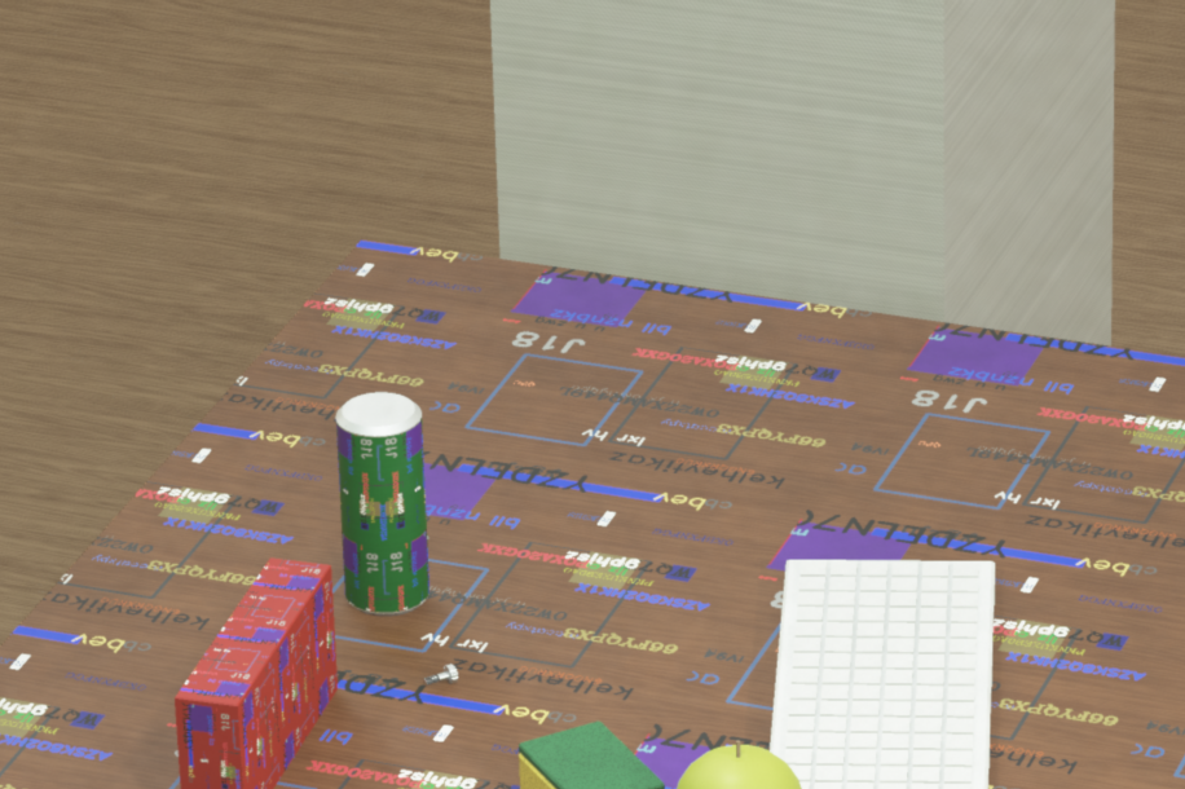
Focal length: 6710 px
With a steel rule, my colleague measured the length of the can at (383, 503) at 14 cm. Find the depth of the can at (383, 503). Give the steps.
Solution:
Physical size ≈ 14.0 cm (given)
Edge pixels: (377, 393), (387, 616)
Size in pixels = √((387 − 377)² + (616 − 393)²) = 223 px
Distance from the camera = focal length × physical size / size in pixels = 6710 × 14.0 / 223 = 421.3 cm
